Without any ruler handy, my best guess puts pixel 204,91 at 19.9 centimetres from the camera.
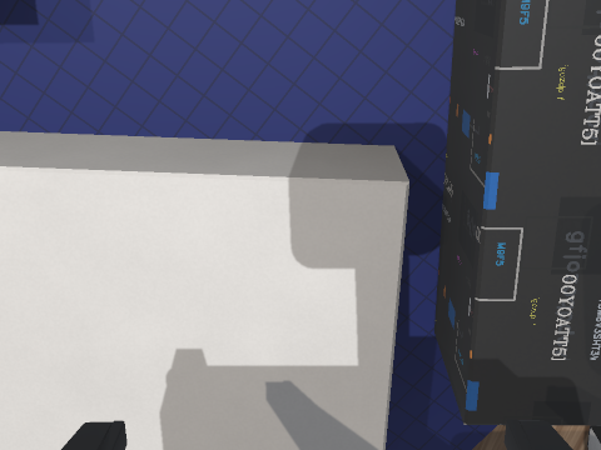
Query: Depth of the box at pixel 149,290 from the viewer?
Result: 16.6 centimetres.
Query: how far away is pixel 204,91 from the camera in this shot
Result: 18.5 centimetres.
